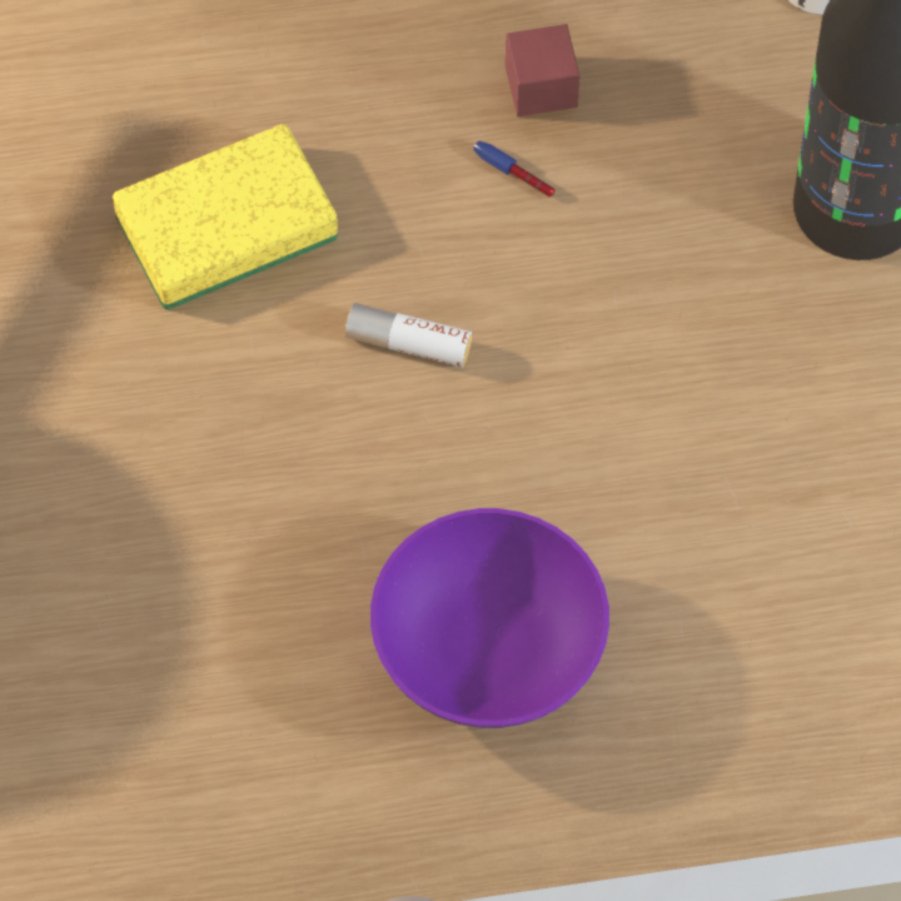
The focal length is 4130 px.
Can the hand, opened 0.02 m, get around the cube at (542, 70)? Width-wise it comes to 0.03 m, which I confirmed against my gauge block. no
